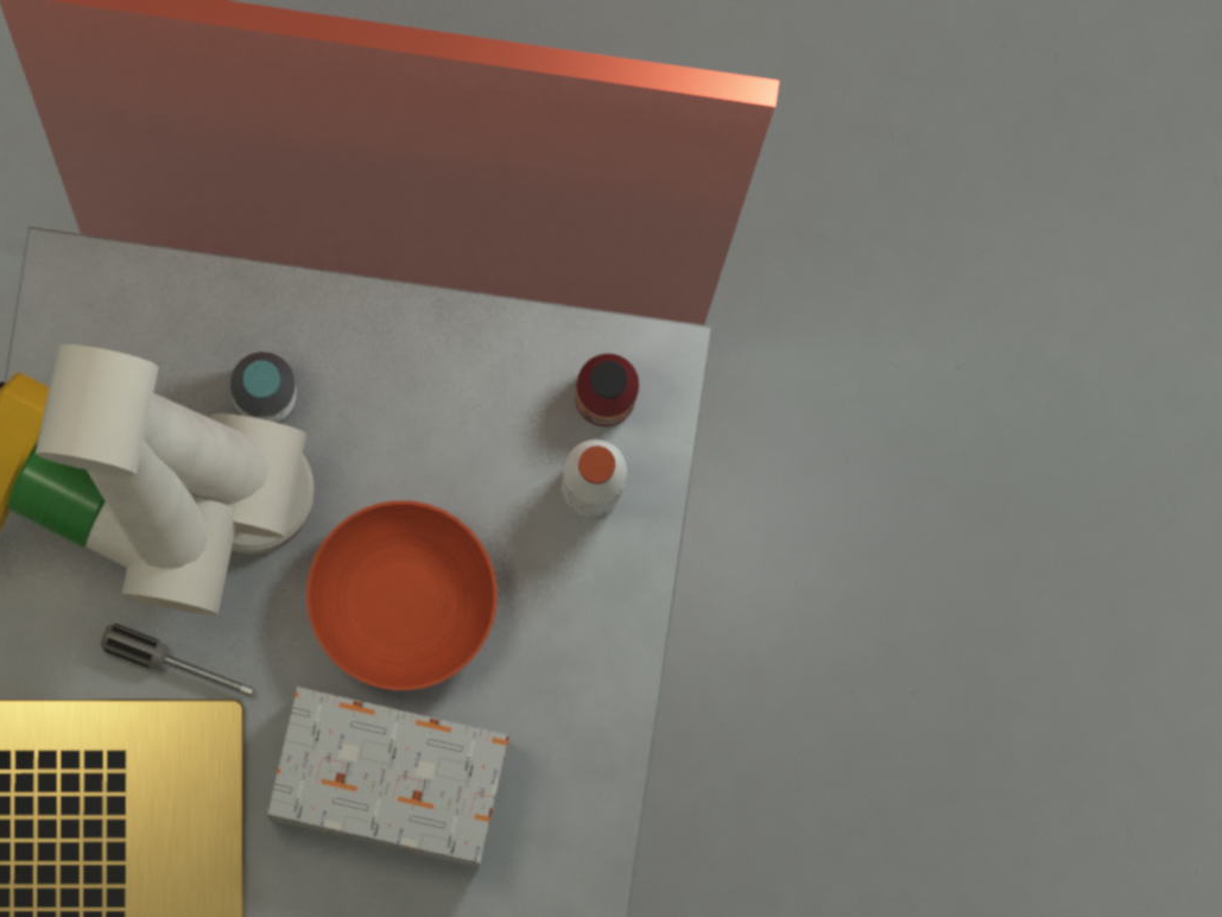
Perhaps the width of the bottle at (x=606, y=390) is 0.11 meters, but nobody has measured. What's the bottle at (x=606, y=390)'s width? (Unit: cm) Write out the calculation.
Depth ≈ 508.8 cm
Opposite edges: (575, 390), (638, 390)
Size in the image = 638 − 575 = 63 px
Focal length ≈ 6200 px
Physical size = depth × size in the image / focal length = 508.8 × 63 / 6200 = 5.2 cm
